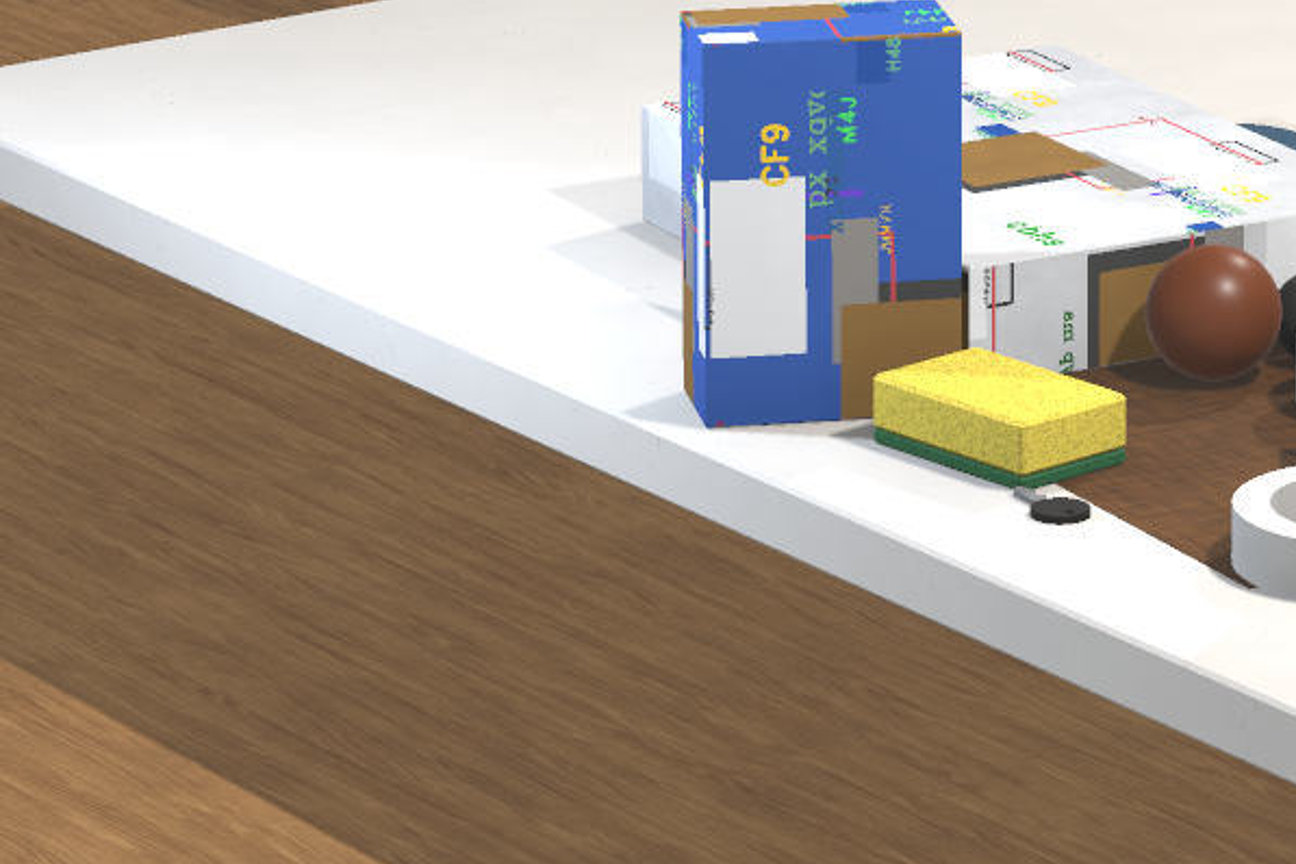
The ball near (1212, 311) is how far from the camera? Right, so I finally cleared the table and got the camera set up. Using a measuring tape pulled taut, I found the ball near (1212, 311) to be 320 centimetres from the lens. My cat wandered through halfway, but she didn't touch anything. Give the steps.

Depth = 320.0 cm (from the question)
There's nothing to calculate: the depth is 320.0 cm.
